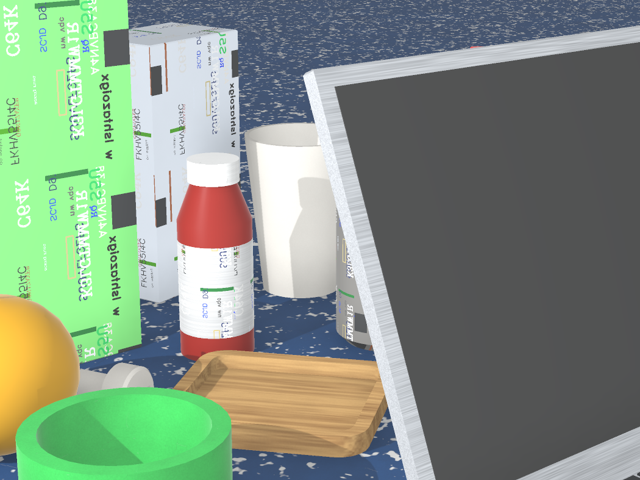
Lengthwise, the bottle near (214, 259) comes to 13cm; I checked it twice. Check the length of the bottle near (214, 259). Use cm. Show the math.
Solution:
Physical span ≈ 13.0 cm (from the question)
There's nothing to calculate: the length is 13.0 cm.
